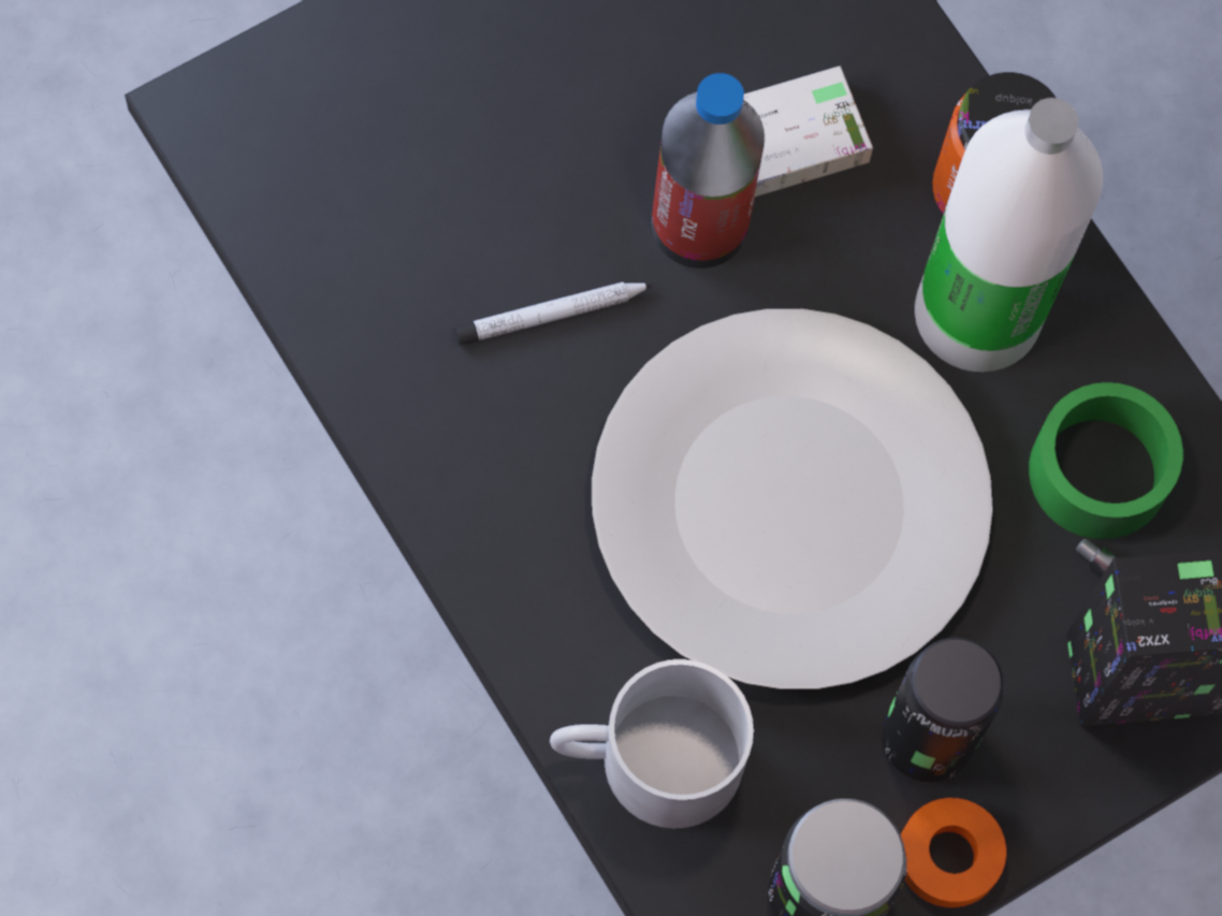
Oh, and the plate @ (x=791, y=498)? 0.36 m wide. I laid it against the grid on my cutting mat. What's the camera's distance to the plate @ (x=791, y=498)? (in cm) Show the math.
True size ≈ 36.0 cm (given)
Edges: (593, 498), (990, 498)
Size in the image = 990 - 593 = 397 px
Focal length ≈ 3230 px
Depth = focal length × true size / size in the image = 3230 × 36.0 / 397 = 292.9 cm
